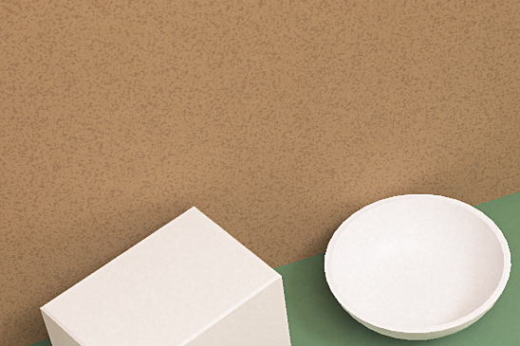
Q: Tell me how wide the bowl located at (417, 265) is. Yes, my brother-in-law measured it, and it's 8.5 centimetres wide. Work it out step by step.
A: Actual size ≈ 8.5 cm (your figure)
No estimate is needed, so the answer is 8.5 cm.
